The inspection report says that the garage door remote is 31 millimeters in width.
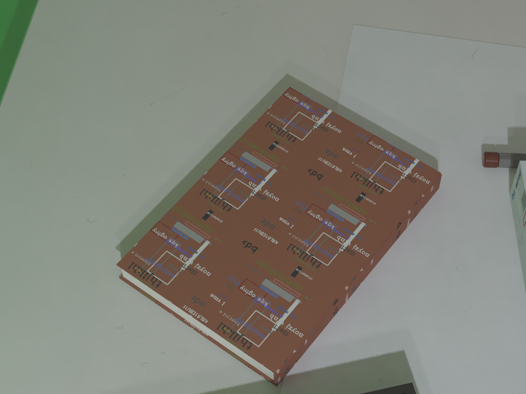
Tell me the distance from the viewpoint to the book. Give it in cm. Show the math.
True span: about 12.4 cm
Opposite edges: (210, 168), (356, 288)
Apparent span = sqrt((356 - 210)^2 + (288 - 168)^2) = 189 px
Focal length: about 1100 px
Depth = focal length * true span / apparent span = 1100 * 12.4 / 189 = 72.2 cm
